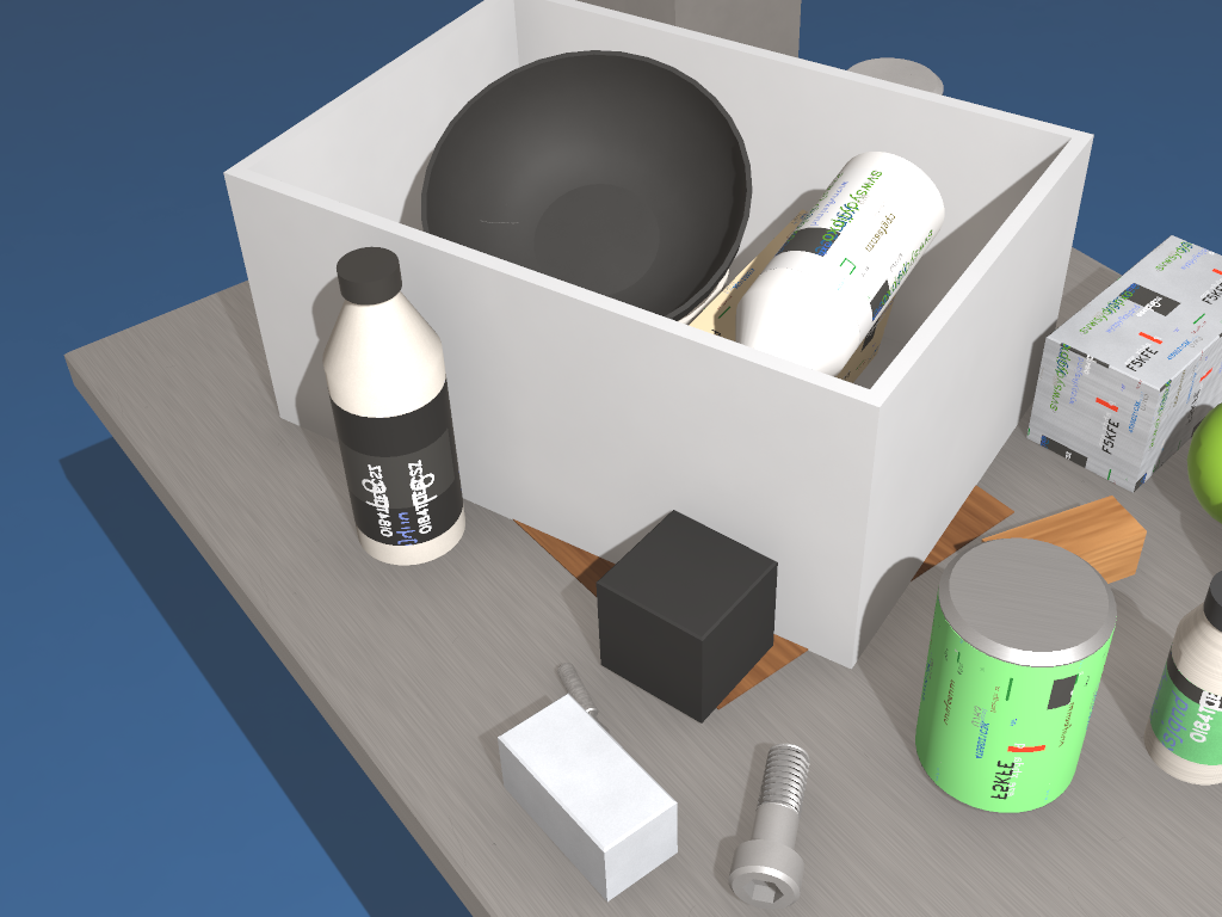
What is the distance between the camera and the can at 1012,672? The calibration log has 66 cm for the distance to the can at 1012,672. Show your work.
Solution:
Depth ≈ 66.0 cm (as stated)
So the depth is 66.0 cm.
